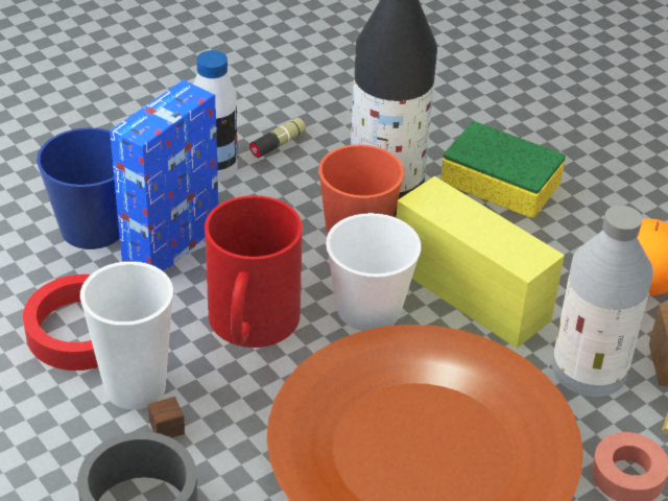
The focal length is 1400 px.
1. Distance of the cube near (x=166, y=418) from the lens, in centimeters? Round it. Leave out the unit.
116
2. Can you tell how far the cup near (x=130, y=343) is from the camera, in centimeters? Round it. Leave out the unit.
114
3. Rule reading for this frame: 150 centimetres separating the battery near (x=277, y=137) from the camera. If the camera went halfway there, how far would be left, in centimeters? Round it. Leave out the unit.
75
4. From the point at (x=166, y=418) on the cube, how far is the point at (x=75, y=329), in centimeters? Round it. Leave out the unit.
16
